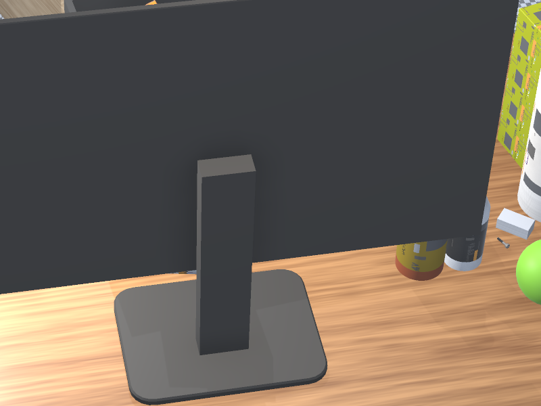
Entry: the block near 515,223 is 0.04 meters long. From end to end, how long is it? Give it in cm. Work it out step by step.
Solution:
Real span = 4.0 cm (given)
No estimate is needed, so the answer is 4.0 cm.
